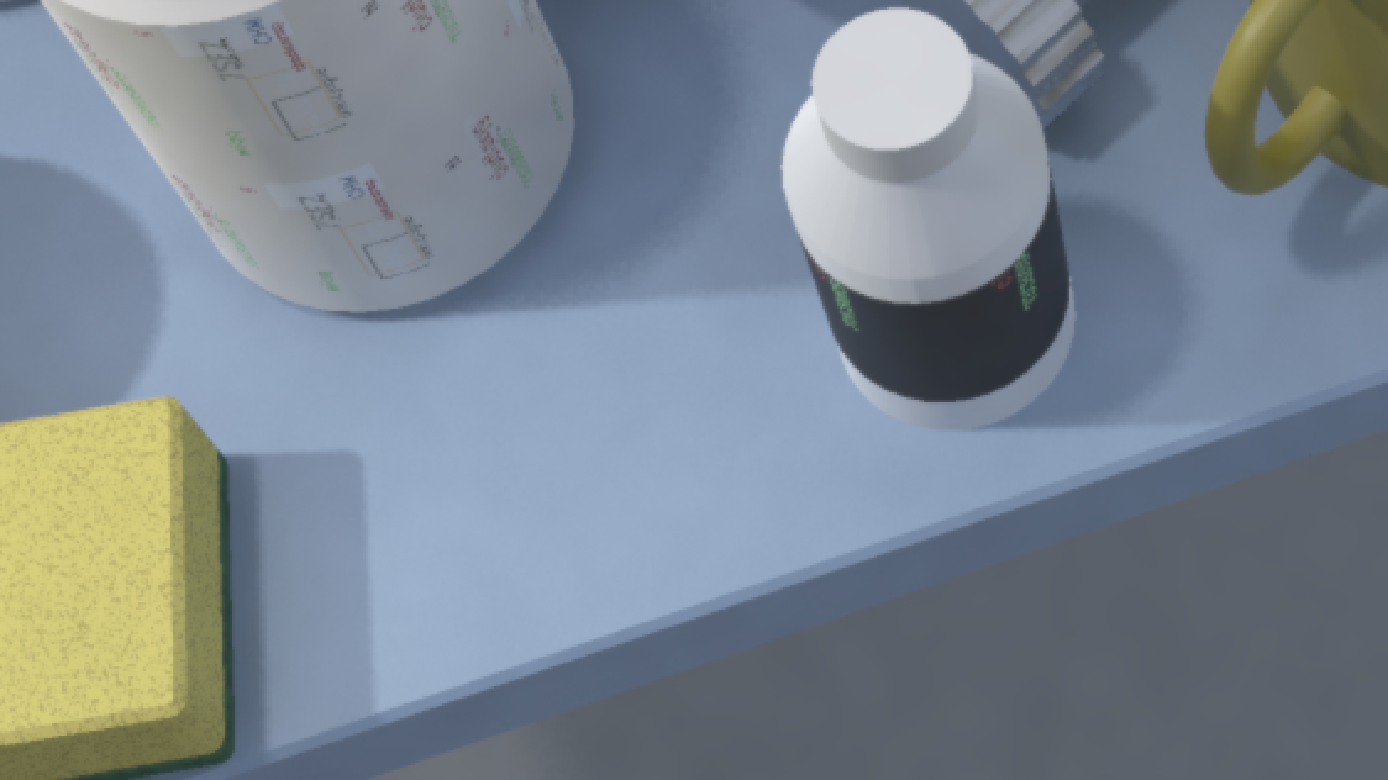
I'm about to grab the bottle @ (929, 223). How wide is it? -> About 0.05 m
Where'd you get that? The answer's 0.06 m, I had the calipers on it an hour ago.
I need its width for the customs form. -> 0.06 m
